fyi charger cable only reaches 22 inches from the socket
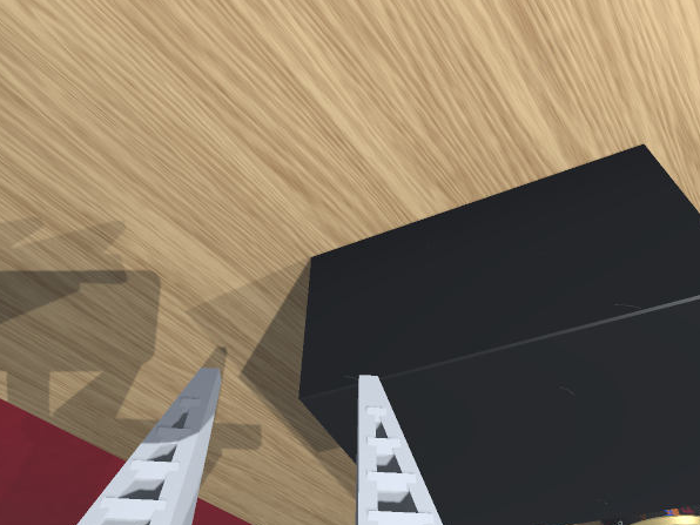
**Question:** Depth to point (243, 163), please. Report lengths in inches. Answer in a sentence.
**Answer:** It's roughly 9.6 inches from the lens.

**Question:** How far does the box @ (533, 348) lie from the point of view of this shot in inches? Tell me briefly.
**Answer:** Approximately 7.6 inches.

